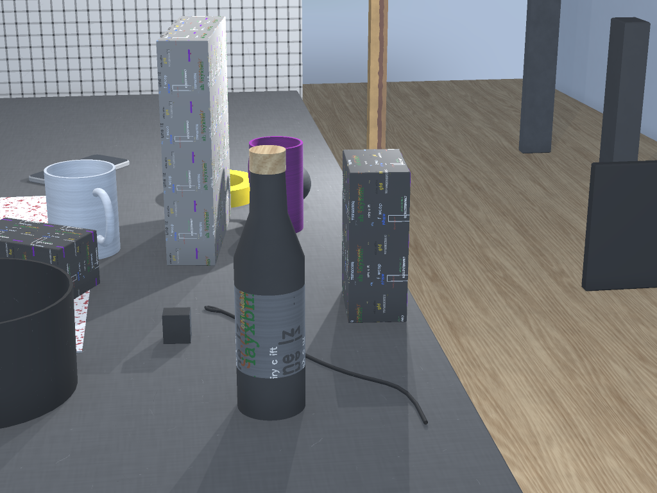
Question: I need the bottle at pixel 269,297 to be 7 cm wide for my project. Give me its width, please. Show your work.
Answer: Depth ≈ 94.6 cm
Edge pixels: (234, 283), (304, 282)
Size in pixels = √((304 − 234)² + (283 − 282)²) = 70 px
Focal length ≈ 1130 px
Physical size = depth × size in pixels / focal length = 94.6 × 70 / 1130 = 5.9 cm
